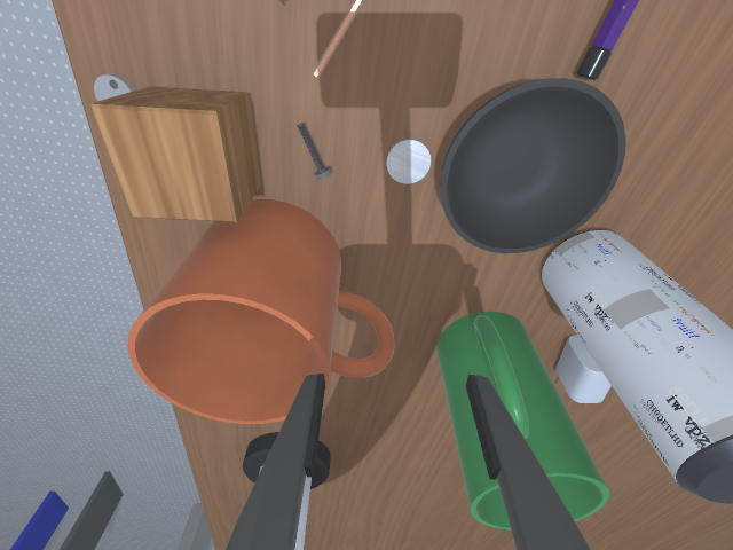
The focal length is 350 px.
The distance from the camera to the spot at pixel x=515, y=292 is 24.5 cm.
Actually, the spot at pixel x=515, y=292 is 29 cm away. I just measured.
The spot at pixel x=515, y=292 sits 29 cm from the camera.
